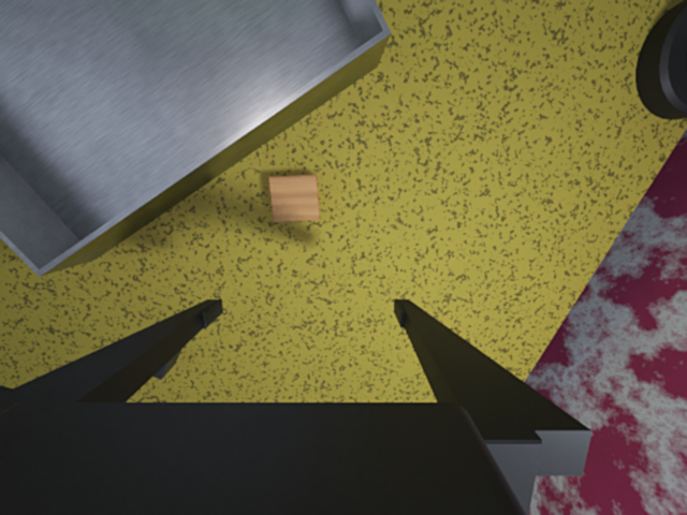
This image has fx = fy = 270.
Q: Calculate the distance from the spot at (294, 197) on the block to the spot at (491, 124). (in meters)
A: 0.178
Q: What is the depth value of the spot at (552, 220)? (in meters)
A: 0.253
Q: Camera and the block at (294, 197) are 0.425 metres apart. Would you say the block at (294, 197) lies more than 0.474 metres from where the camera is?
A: Nope.
